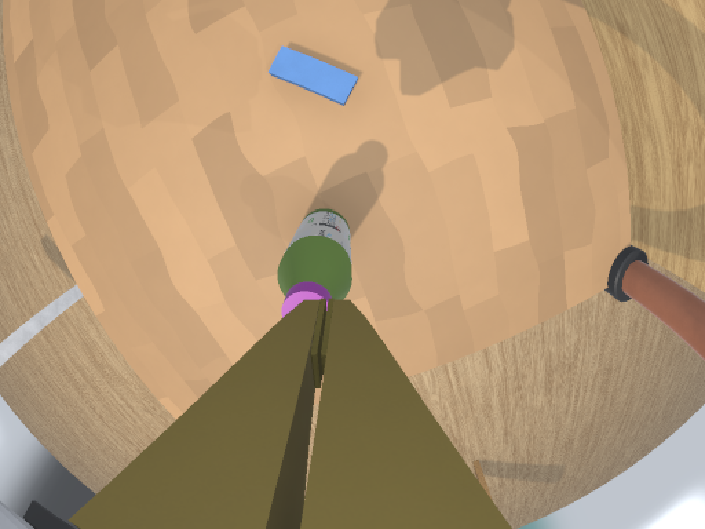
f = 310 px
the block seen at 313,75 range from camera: 254 millimetres
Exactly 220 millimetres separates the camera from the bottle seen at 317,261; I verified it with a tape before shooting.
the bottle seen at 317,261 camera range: 220 millimetres
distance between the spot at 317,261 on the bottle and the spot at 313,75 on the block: 201 millimetres
